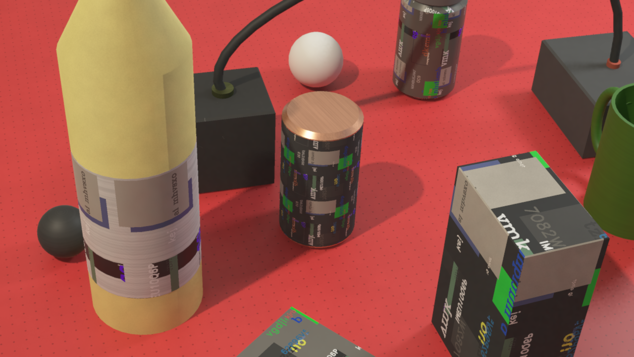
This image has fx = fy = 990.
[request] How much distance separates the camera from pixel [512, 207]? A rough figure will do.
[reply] The camera is 26 inches from pixel [512, 207].
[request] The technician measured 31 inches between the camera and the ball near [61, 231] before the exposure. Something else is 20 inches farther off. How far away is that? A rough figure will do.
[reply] That would be 51 inches.
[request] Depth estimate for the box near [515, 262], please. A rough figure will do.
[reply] The camera is 25 inches from the box near [515, 262].
